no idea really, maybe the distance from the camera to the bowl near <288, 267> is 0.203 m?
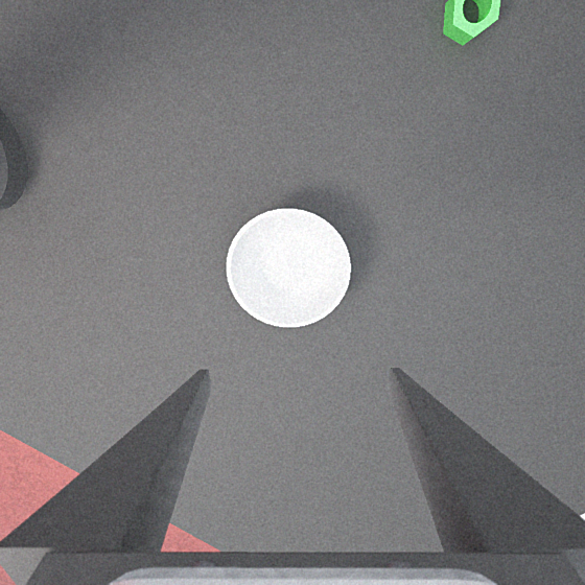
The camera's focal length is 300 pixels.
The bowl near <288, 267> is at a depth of 0.247 m.
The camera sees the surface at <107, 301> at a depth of 0.267 m.
